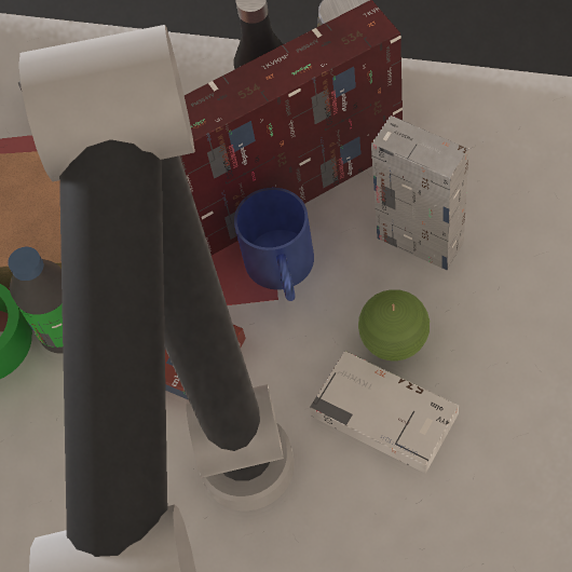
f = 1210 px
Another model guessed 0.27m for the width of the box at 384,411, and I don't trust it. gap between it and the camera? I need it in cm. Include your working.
Physical size ≈ 7.6 cm
Opposite edges: (367, 444), (400, 377)
Size in pixels = √((400 - 367)² + (444 - 377)²) = 75 px
Depth = focal length × physical size / size in pixels = 1210 × 7.6 / 75 = 122.6 cm
